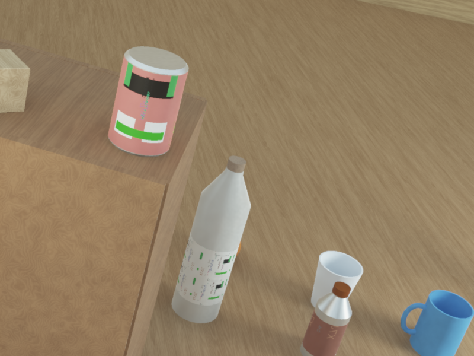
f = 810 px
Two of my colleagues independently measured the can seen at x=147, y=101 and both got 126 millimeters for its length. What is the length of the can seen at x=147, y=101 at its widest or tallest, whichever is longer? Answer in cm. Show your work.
Actual span ~ 12.6 cm (as stated)
No estimate is needed, so the answer is 12.6 cm.
